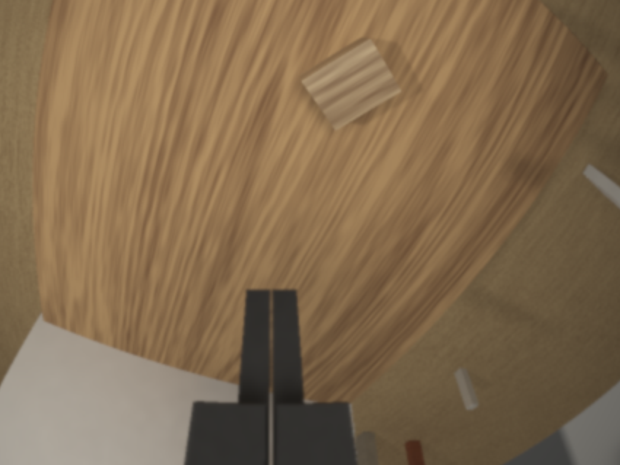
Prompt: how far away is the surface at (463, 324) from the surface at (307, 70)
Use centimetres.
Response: 183.2

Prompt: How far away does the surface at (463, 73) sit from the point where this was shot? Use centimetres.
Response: 32

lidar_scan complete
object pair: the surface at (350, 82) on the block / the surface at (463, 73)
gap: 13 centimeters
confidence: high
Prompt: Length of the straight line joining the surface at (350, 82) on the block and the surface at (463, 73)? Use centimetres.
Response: 13

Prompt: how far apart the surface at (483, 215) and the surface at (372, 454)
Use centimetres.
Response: 256.9

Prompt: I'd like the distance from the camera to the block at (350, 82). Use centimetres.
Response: 28.9

